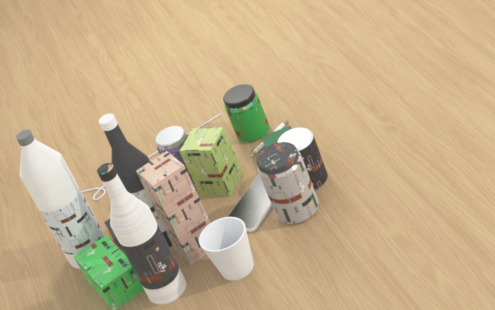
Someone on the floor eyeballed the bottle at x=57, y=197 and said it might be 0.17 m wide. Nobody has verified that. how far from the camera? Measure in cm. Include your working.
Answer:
True size ~ 8.6 cm
Opposite edges: (37, 207), (77, 184)
Size in pixels = sqrt((77 - 37)**2 + (207 - 184)**2) = 46 px
Focal length ~ 1110 px
Depth = focal length * true size / size in pixels = 1110 * 8.6 / 46 = 207.5 cm
